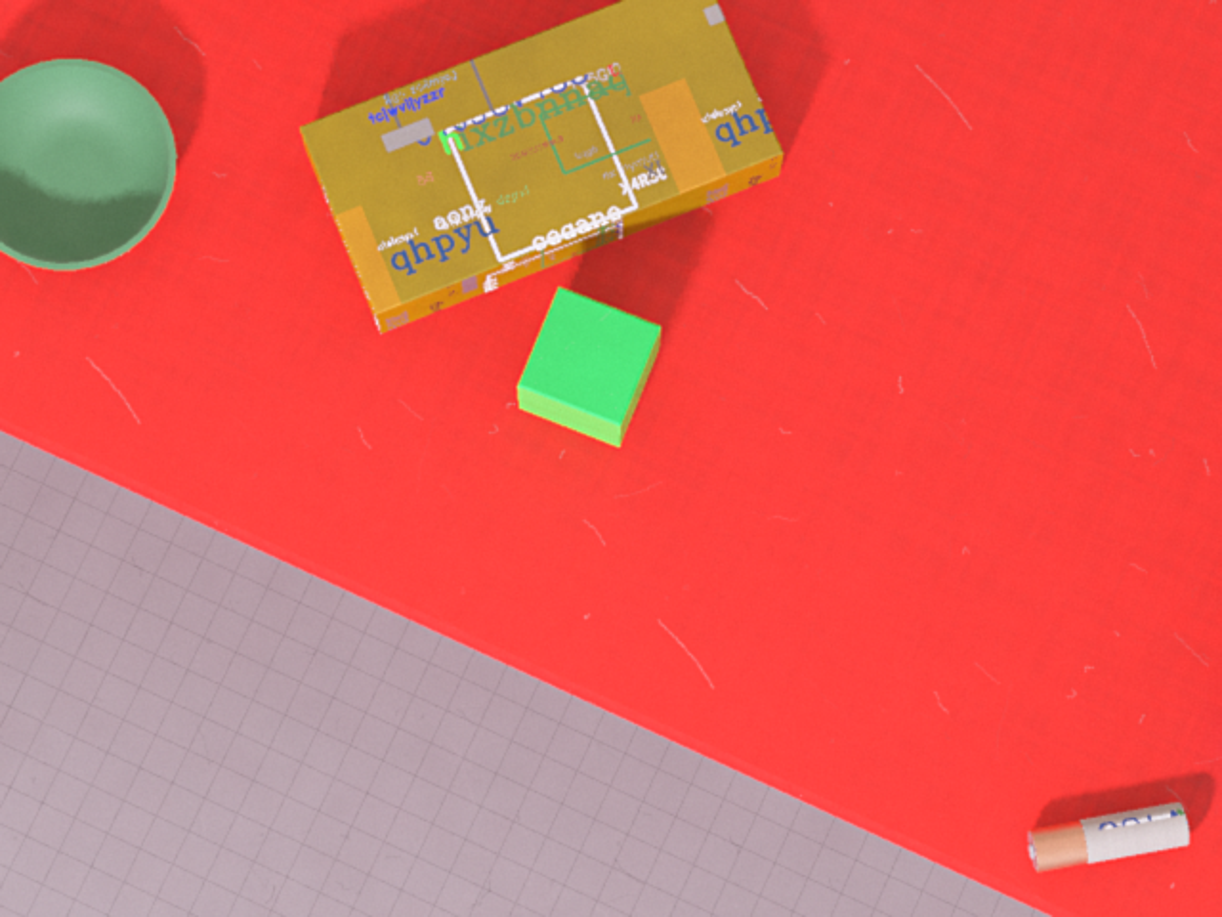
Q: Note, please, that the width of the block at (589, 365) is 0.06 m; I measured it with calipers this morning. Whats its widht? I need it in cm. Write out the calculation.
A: Real size = 6.0 cm (given)
No estimate is needed, so the answer is 6.0 cm.
